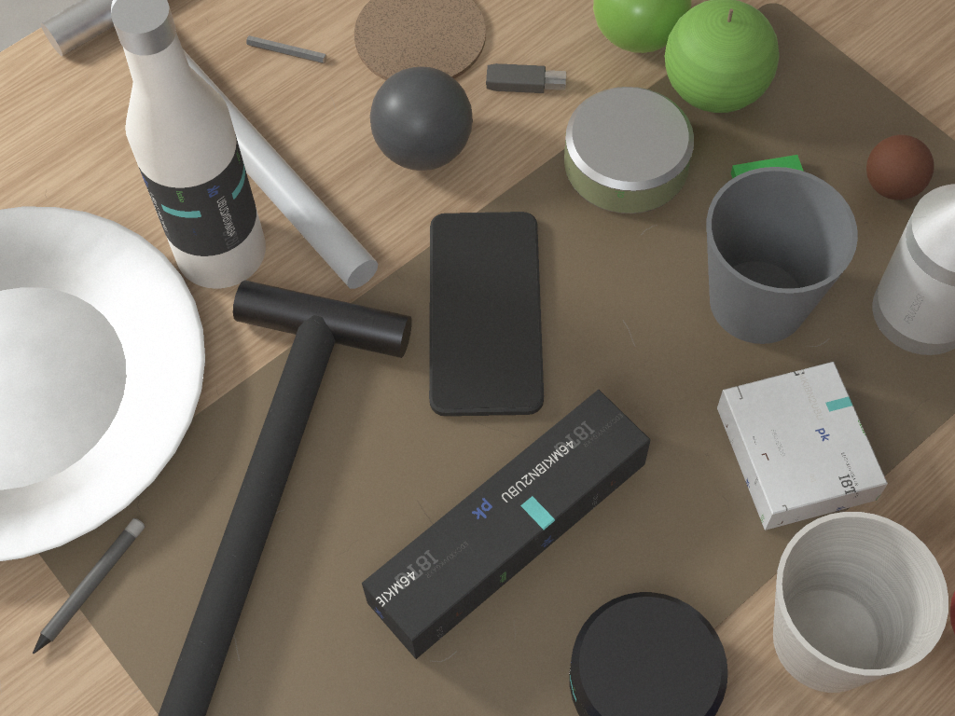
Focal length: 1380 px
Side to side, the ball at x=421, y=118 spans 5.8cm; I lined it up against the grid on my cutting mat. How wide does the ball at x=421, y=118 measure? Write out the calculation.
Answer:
Physical size ≈ 5.8 cm (as stated)
There's nothing to calculate: the width is 5.8 cm.
